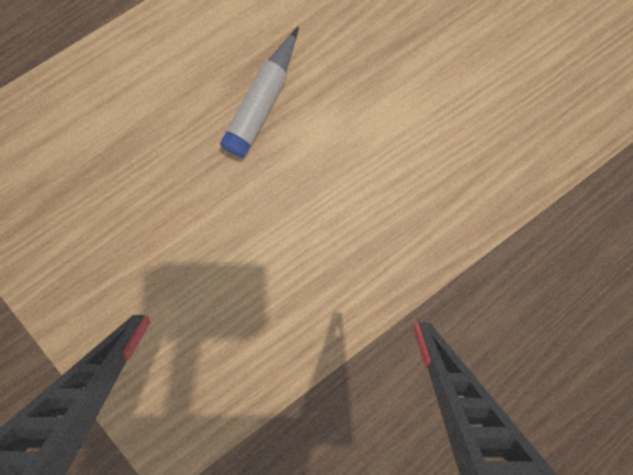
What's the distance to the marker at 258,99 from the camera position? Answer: 0.211 m
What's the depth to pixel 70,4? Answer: 0.218 m
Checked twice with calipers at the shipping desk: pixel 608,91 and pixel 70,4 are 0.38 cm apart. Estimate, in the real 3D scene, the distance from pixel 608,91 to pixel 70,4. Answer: Roughly 0.383 m. The 0.38 cm figure must have the wrong number or unit.
